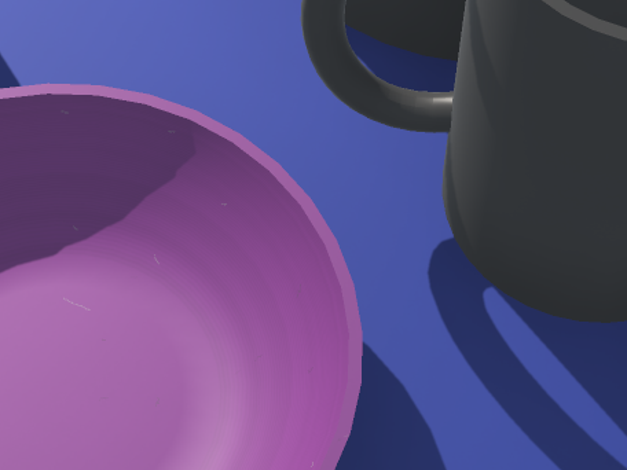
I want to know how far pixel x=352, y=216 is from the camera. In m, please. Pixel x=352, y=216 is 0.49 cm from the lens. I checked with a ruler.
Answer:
0.49 cm can't be right. It looks like about 0.489m.
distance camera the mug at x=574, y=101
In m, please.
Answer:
I'd say 0.402m.
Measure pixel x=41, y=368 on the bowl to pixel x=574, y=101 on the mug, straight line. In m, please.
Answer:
They're about 0.144m apart.
